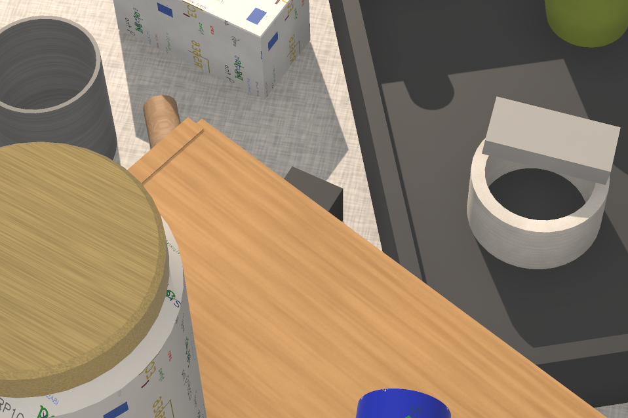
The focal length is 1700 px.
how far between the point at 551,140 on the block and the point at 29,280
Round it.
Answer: 0.71m
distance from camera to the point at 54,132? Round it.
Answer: 1.17m
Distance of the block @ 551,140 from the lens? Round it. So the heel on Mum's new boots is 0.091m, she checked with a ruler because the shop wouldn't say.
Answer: 1.16m
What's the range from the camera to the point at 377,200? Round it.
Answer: 1.18m
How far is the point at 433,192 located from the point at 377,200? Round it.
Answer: 0.06m
